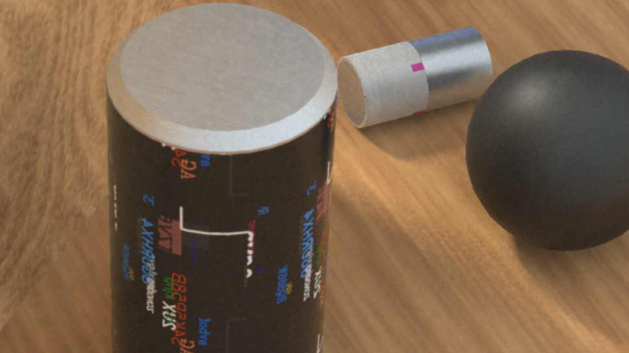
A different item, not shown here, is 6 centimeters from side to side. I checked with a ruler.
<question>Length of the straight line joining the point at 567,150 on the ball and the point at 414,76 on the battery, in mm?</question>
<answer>93 mm.</answer>
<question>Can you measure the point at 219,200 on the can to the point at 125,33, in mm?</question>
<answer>136 mm.</answer>
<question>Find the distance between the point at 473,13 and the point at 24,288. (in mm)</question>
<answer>222 mm.</answer>
